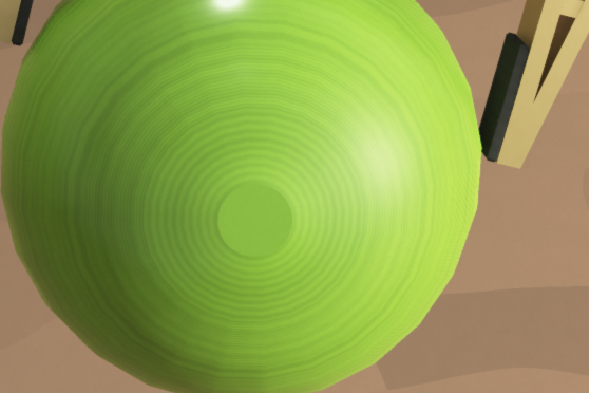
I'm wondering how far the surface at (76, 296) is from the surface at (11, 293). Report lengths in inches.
11.8 inches
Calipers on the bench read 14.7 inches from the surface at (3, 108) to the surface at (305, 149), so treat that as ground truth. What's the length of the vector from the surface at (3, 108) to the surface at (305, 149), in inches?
Straight line: 14.7 inches.
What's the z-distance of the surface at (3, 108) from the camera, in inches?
It's 27.6 inches away.
